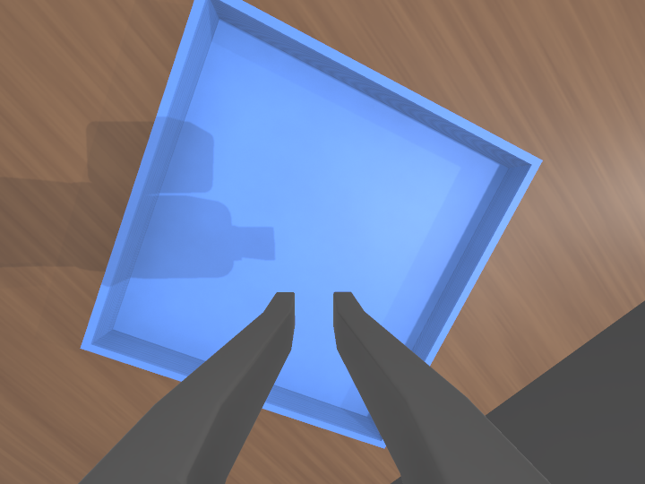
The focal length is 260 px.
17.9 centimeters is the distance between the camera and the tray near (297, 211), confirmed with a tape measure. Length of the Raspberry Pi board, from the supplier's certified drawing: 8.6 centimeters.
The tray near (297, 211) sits 17.9 centimeters from the camera.
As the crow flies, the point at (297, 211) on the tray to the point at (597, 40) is 23.4 centimeters.
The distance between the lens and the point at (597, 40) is 17.4 centimeters.
